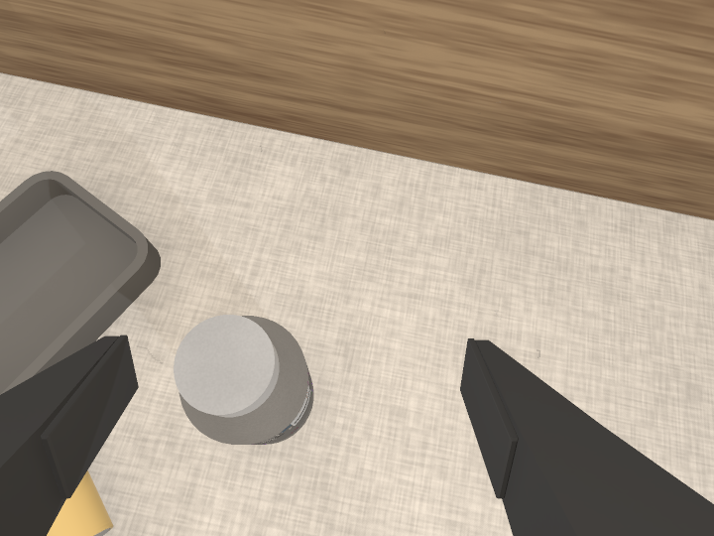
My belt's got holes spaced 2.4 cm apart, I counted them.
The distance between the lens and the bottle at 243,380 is 13.8 cm.
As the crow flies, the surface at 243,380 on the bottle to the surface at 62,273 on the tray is 17.3 cm.
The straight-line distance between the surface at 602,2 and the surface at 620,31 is 2.7 cm.
